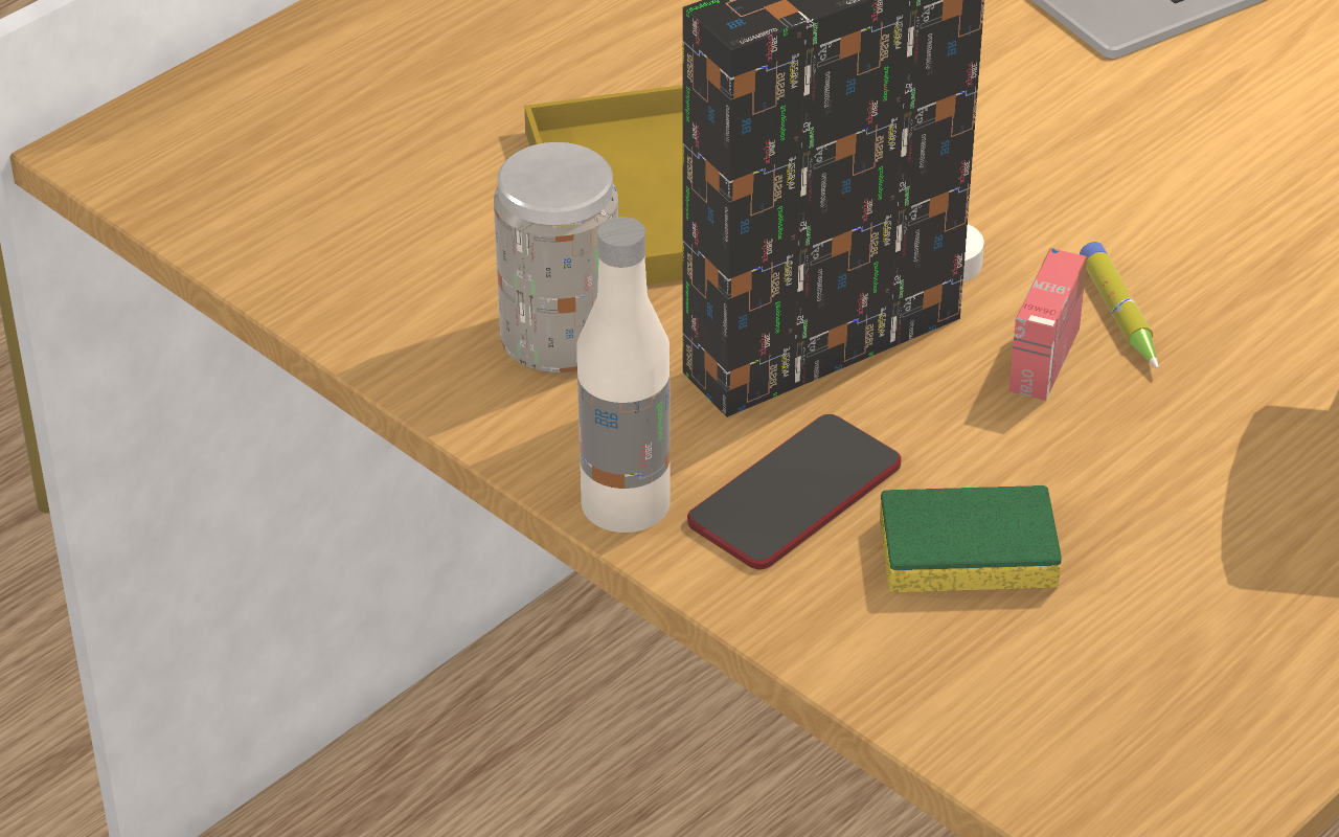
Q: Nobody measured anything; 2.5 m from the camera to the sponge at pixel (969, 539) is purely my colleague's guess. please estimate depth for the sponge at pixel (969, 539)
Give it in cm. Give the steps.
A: Physical span ≈ 11.4 cm
Opposite edges: (883, 541), (1057, 536)
Apparent span = √((1057 - 883)² + (541 - 536)²) = 174 px
Focal length ≈ 3110 px
Depth = focal length · physical span / apparent span = 3110 · 11.4 / 174 = 203.8 cm
